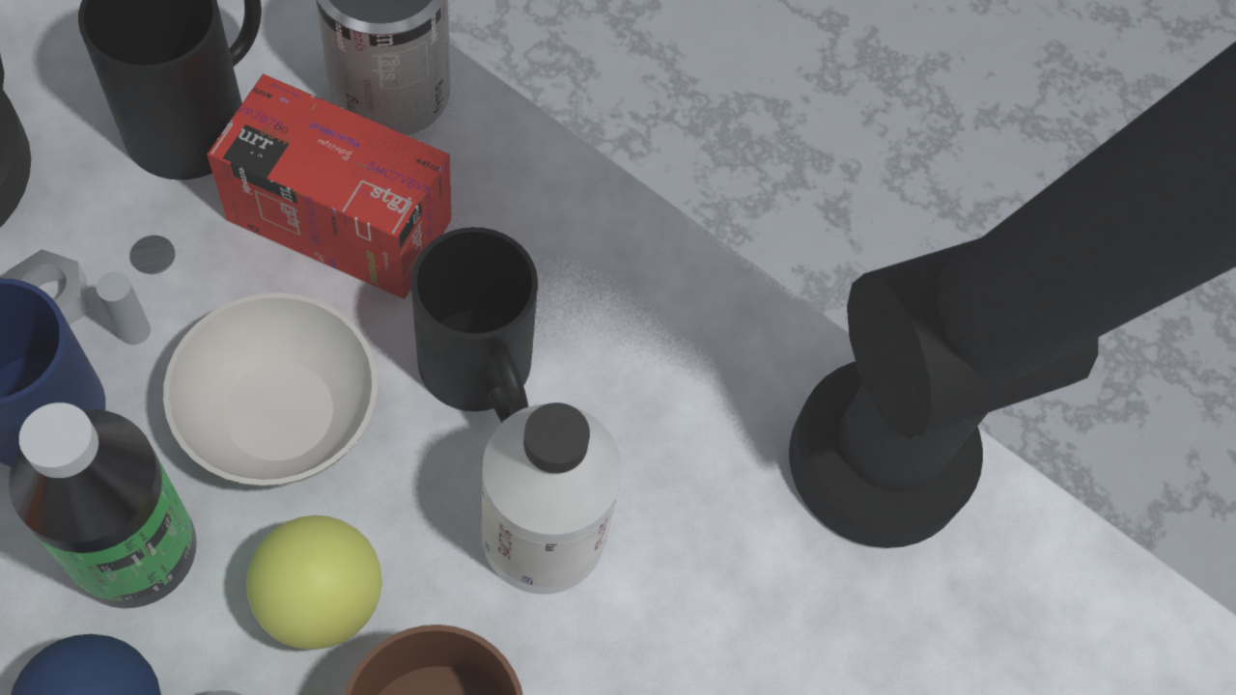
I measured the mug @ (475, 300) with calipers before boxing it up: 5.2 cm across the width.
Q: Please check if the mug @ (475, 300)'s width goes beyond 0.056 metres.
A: Nope
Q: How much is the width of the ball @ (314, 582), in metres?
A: 0.055 metres wide.
